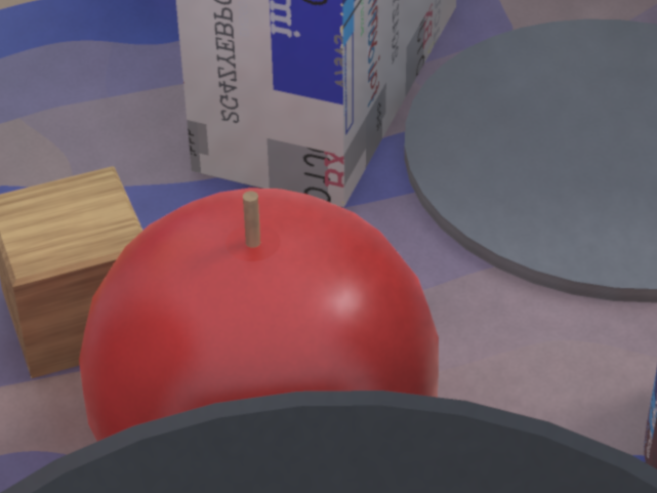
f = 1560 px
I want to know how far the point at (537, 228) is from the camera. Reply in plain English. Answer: Approximately 13 inches.
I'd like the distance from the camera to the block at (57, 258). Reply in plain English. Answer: I'd estimate 12 inches.
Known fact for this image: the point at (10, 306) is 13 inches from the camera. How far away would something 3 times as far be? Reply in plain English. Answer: It works out to 39 inches.
